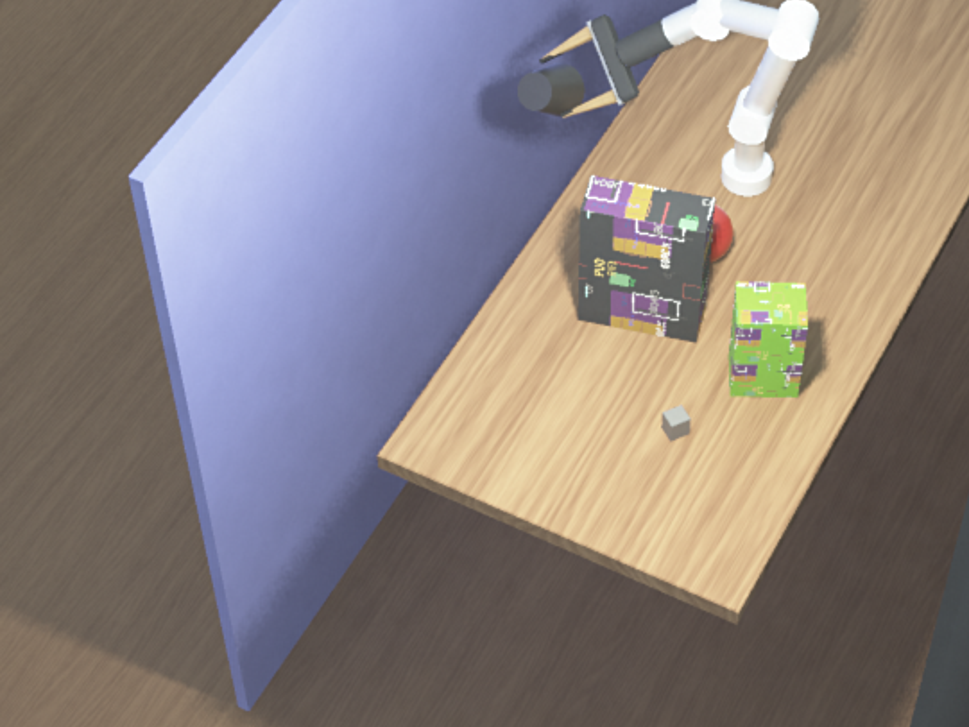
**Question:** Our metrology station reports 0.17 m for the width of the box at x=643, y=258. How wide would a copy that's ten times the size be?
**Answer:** Going by the figure you gave, it's 1.7 m.

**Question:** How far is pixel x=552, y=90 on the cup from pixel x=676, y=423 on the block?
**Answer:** 0.54 m

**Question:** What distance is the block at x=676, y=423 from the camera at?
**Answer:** The camera is 2.95 m from the block at x=676, y=423.

